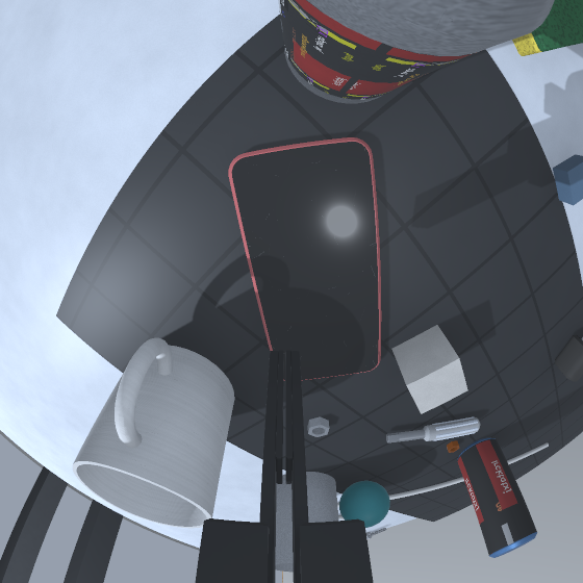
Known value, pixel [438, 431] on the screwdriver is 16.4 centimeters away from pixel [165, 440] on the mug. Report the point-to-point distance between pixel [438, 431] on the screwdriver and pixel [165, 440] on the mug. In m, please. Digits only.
0.164
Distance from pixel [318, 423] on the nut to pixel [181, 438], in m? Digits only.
0.086
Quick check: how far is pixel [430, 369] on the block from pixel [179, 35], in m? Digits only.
0.17
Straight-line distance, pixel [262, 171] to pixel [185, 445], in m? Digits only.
0.107
